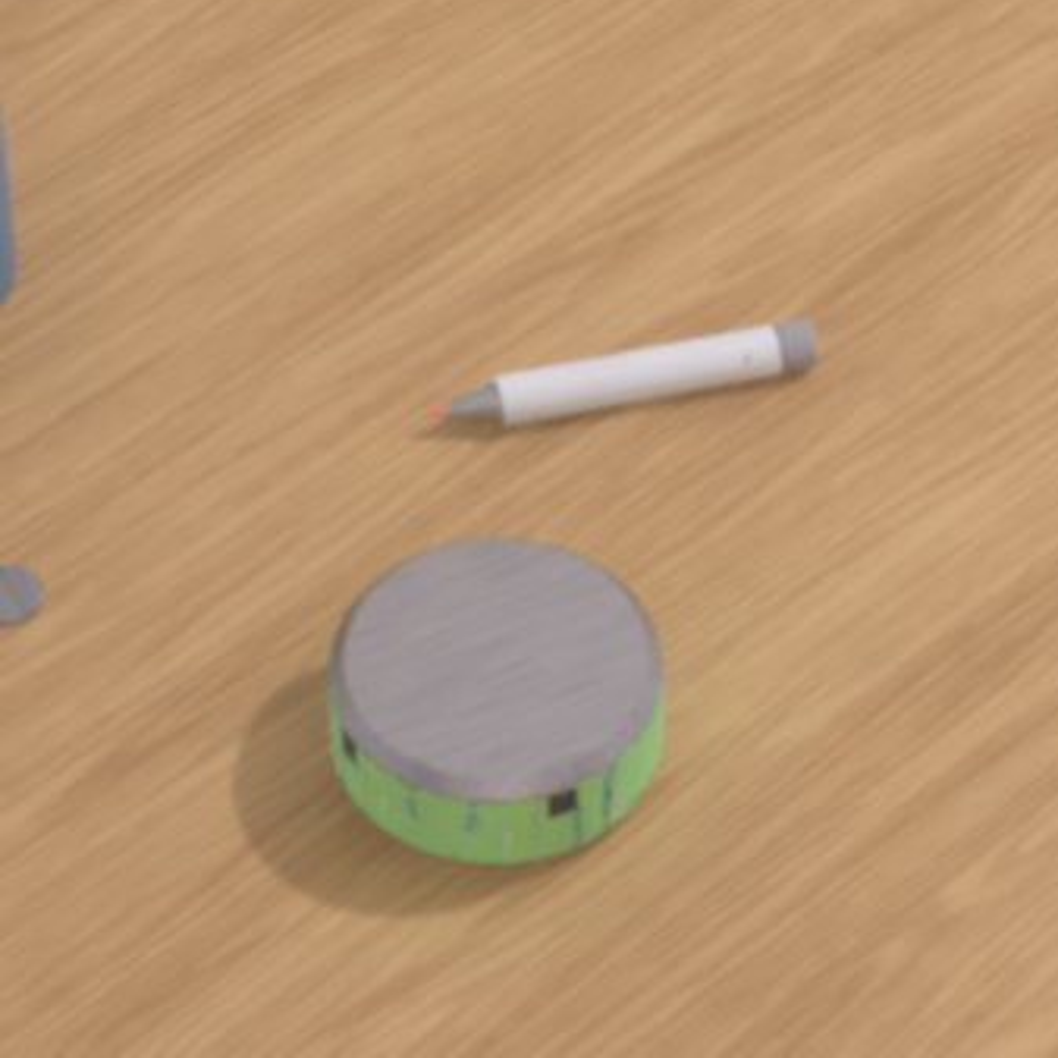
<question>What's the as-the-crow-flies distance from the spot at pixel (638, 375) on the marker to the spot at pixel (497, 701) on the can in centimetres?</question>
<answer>Roughly 14cm.</answer>
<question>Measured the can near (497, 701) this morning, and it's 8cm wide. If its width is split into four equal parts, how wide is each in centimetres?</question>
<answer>Going by the figure you gave, it's 2cm.</answer>
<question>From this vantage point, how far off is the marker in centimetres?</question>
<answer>Depth: 148cm.</answer>
